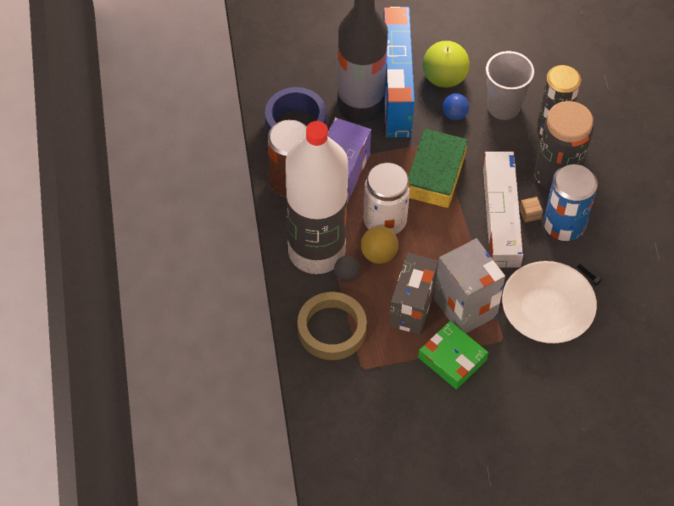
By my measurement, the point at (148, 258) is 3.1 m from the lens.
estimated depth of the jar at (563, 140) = 2.3 m
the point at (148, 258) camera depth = 3.1 m
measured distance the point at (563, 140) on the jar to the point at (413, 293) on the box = 0.3 m
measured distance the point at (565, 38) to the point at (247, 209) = 0.8 m
